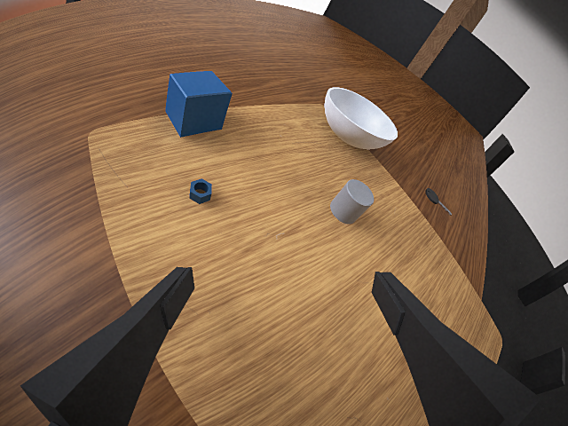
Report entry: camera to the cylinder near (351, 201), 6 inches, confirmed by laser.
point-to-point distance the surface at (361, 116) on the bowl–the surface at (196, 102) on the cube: 7 inches
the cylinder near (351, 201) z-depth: 6 inches
